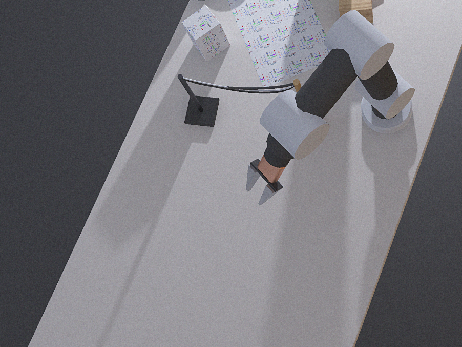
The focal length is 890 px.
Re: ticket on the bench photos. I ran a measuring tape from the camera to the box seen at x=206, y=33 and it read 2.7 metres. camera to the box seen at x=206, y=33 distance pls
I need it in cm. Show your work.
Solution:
Distance = 270.0 cm, as given
Answer: 270.0 cm
